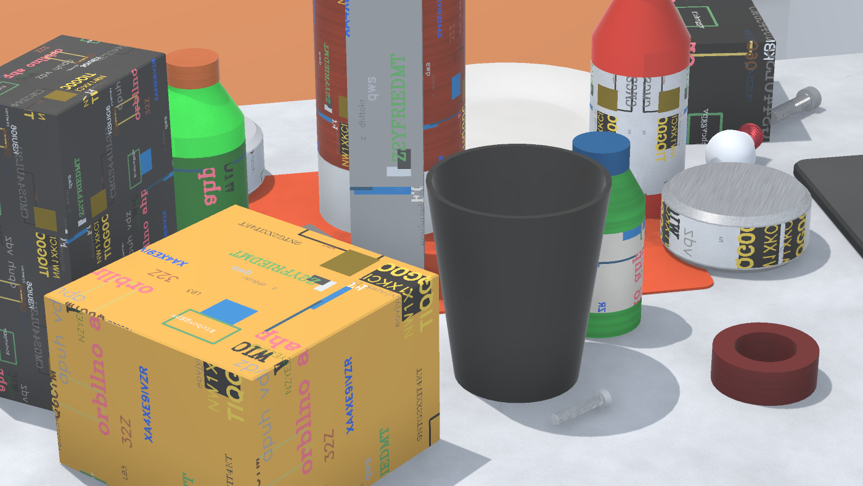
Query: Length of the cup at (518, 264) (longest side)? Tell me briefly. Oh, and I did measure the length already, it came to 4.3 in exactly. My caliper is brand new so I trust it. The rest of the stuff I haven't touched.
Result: 4.3 in.
